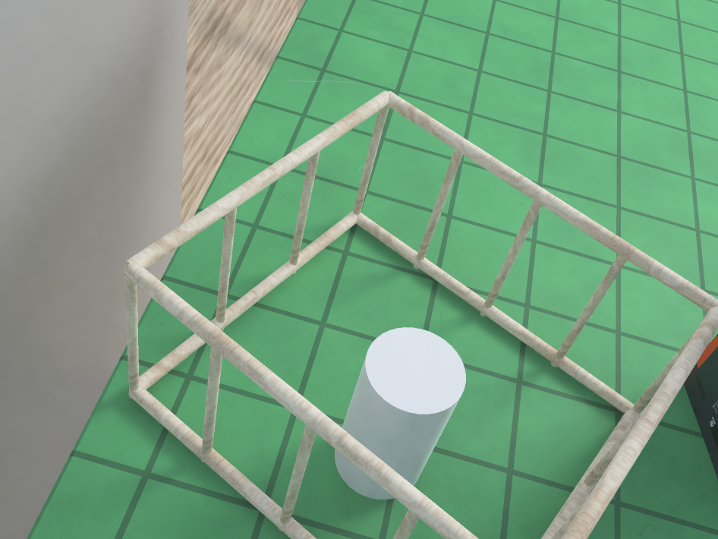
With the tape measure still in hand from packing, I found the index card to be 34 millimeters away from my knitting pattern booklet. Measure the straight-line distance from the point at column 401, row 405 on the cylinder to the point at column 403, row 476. 55 millimeters
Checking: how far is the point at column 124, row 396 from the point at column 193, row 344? 41 millimeters
